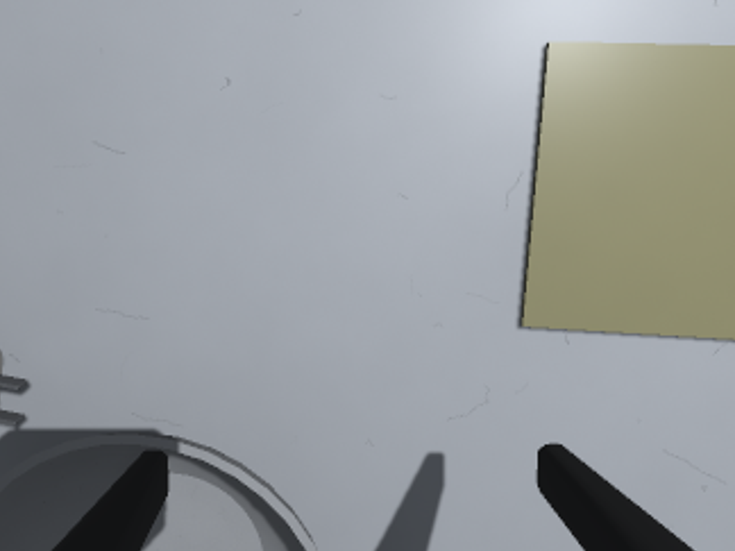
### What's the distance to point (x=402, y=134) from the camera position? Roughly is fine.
The z-distance from the camera to point (x=402, y=134) is 19 cm.

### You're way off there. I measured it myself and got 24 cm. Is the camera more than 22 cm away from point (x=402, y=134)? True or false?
true

